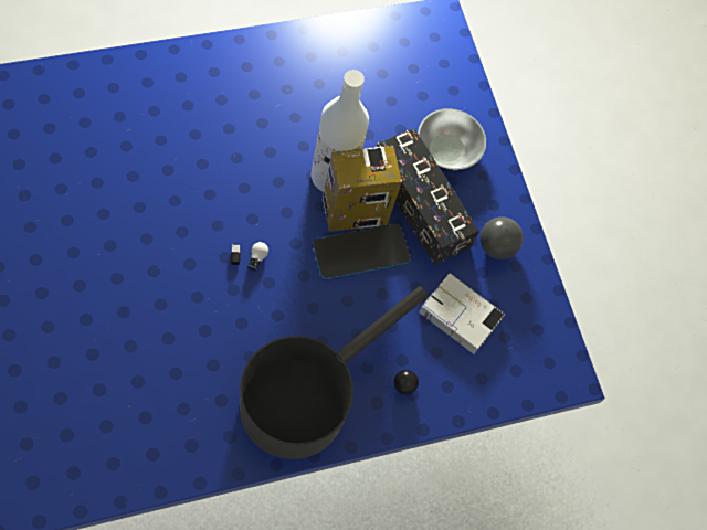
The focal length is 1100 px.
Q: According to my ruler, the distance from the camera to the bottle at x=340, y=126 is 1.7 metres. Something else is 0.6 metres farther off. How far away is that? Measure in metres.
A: 2.3 metres.
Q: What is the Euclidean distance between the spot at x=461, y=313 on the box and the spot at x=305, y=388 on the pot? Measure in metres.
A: Around 0.28 metres.
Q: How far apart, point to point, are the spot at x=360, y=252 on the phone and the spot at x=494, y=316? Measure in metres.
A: Around 0.25 metres.
